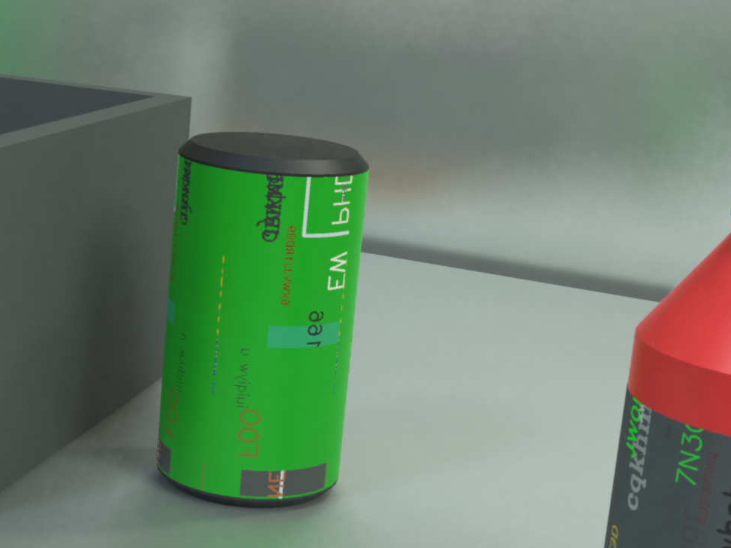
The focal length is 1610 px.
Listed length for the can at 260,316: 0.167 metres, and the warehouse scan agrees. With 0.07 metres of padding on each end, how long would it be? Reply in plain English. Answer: That comes to 0.307 metres.
